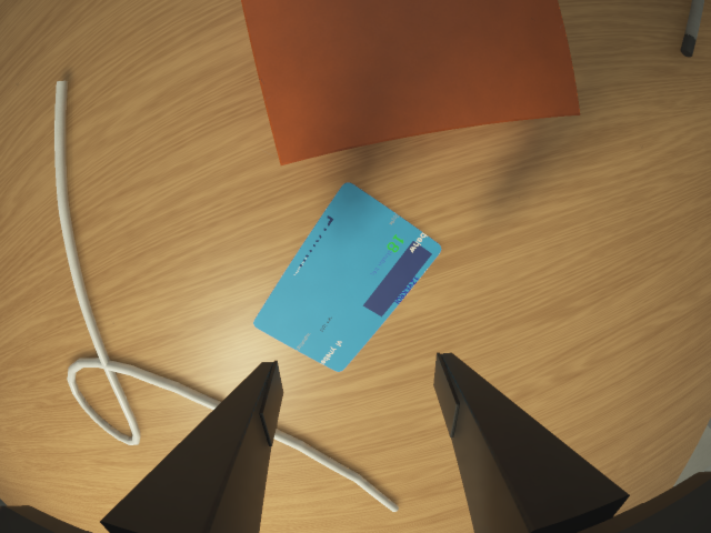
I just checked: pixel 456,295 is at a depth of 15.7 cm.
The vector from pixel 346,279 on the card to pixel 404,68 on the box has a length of 8.9 cm.
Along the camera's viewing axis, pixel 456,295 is 15.7 cm out.
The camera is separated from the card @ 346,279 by 15.2 cm.
